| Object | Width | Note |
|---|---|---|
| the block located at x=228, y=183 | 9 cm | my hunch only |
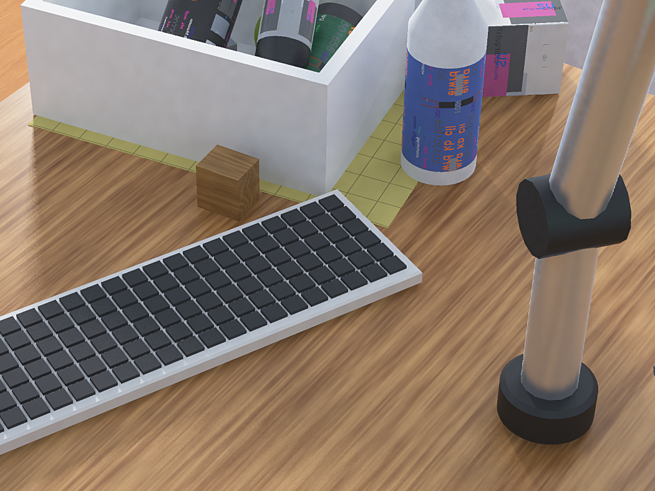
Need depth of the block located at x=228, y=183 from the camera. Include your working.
True size ≈ 6.0 cm
Endpoints: (195, 171), (259, 193)
Size in pixels = sqrt((259 - 195)^2 + (193 - 171)^2) = 68 px
Focal length ≈ 1730 px
Distance = focal length * true size / size in pixels = 1730 * 6.0 / 68 = 152.6 cm
